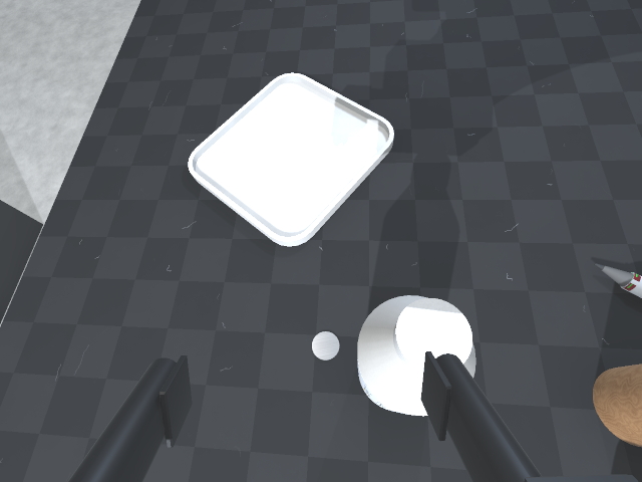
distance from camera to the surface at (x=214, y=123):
434 mm
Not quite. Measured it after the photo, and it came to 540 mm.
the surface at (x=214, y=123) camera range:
540 mm
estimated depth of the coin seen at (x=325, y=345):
383 mm
